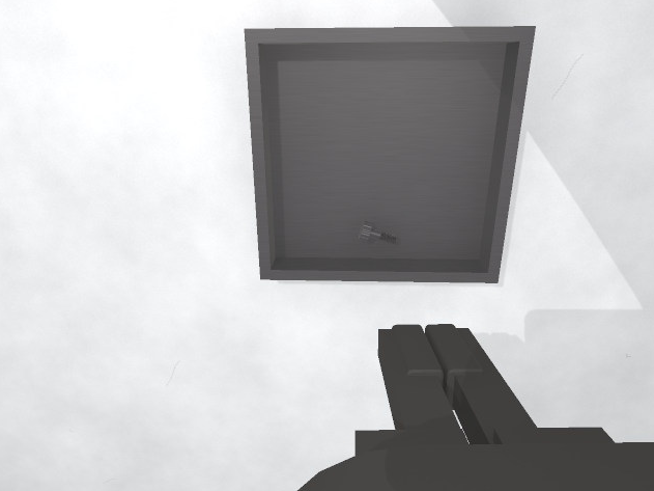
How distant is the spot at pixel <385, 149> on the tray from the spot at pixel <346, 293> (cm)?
about 9.5 cm
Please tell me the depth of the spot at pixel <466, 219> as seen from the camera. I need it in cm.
about 27.2 cm
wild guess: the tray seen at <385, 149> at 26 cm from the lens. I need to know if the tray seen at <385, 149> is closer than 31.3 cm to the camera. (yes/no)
yes
